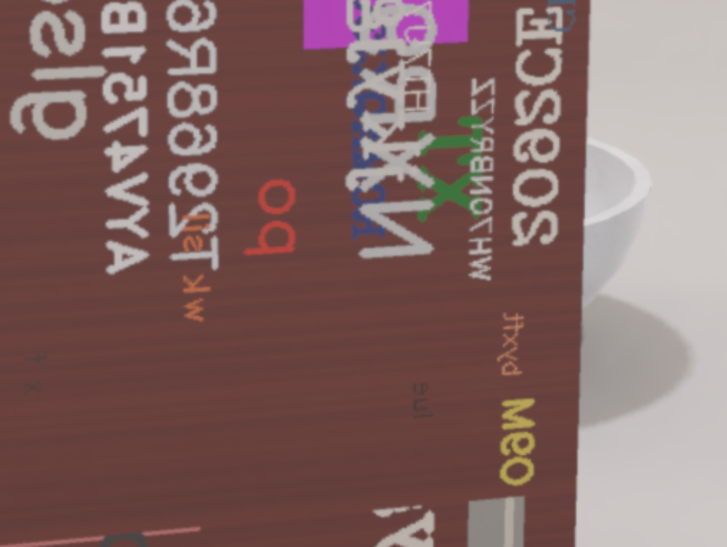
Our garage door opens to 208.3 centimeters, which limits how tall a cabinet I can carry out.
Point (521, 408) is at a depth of 36 centimeters.
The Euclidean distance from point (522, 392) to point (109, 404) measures 5.5 centimeters.
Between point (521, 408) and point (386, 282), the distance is 2.6 centimeters.
